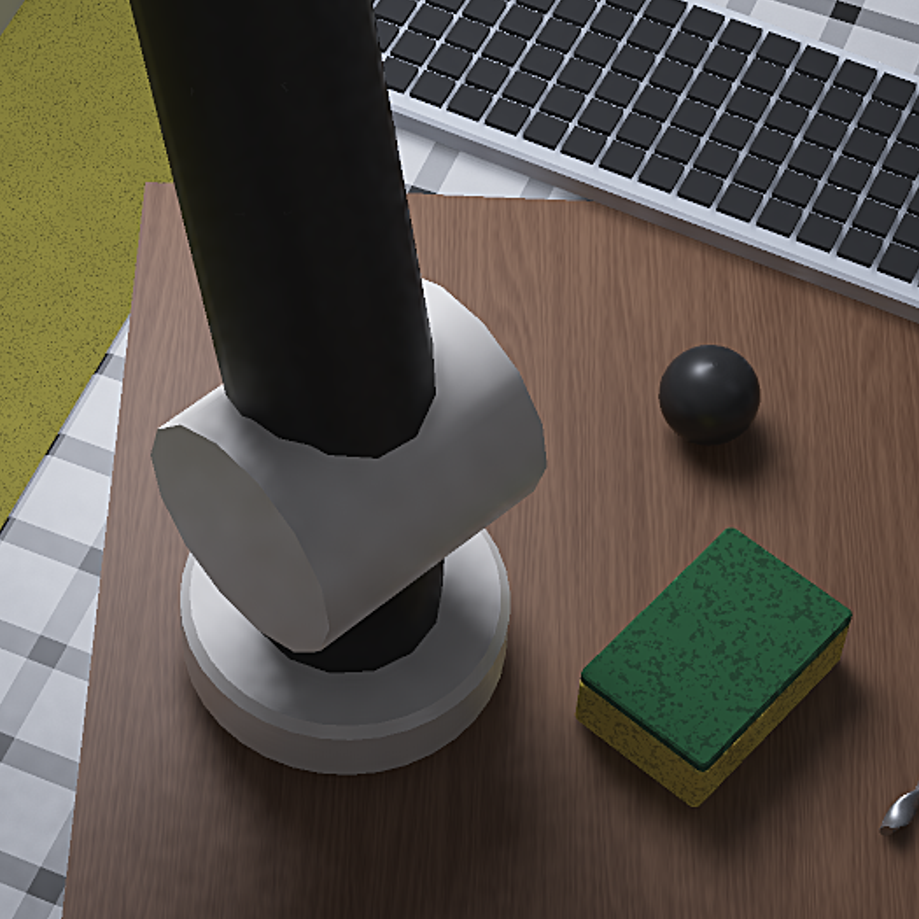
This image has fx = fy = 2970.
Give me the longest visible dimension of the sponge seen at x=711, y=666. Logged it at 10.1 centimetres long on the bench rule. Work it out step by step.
Physical size ~ 10.1 cm, as given
Answer: 10.1 cm
